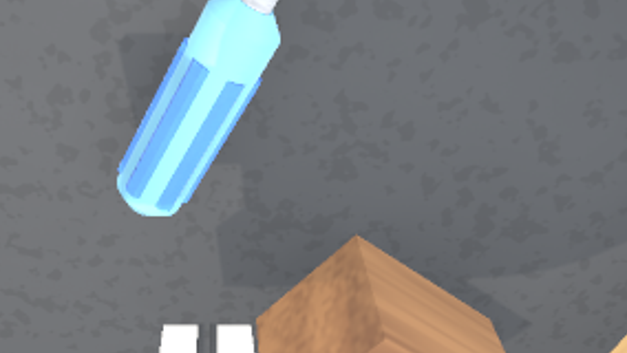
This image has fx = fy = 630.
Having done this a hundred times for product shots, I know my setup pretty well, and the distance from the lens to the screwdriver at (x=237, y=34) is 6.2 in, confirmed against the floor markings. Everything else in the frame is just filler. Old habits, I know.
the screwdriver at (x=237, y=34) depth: 6.2 in
